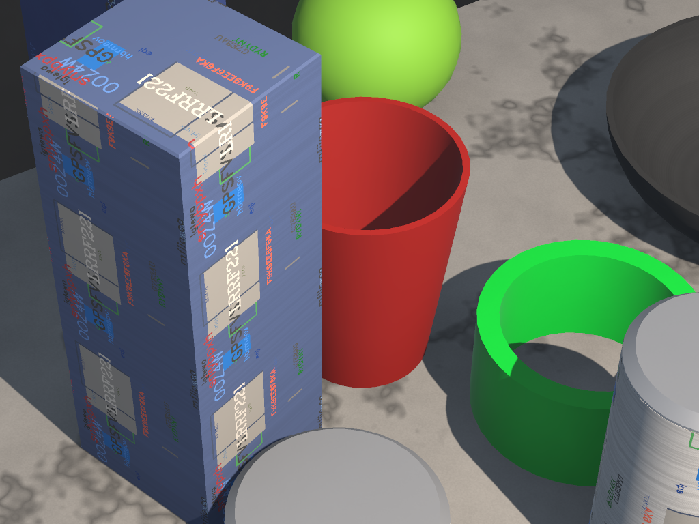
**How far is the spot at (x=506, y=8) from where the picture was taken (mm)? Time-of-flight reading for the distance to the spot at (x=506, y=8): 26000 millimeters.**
That 26000 millimeters doesn't fit this picture. I'd estimate 906 millimeters.

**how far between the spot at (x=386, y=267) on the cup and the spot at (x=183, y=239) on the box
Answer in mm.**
I'd say 128 millimeters.

